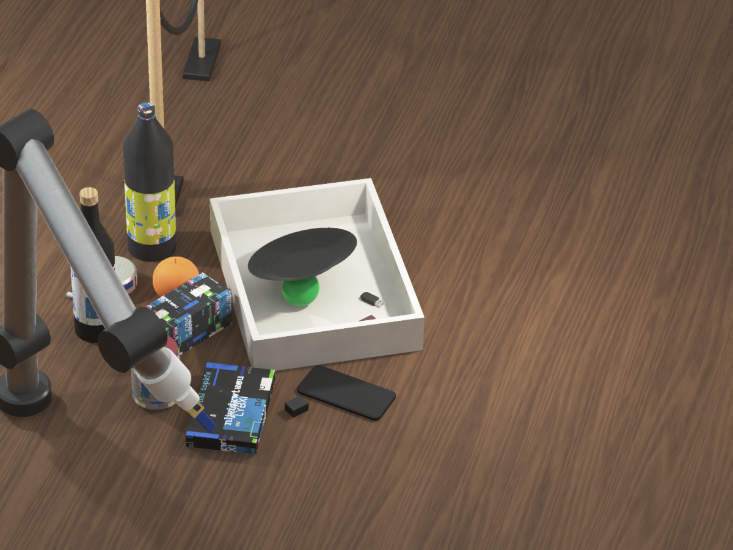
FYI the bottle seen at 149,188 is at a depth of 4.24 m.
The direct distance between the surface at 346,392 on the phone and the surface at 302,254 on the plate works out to 0.29 m.
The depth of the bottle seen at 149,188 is 4.24 m.
